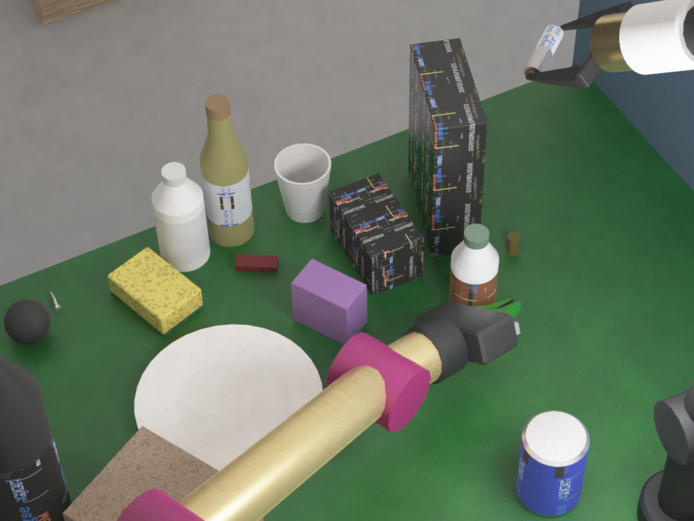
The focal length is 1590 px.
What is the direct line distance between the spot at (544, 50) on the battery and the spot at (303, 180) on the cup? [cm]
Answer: 48 cm.
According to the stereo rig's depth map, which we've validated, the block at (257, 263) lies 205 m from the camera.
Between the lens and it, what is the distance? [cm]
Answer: That 205 m doesn't fit this picture. I'd estimate 205 cm.
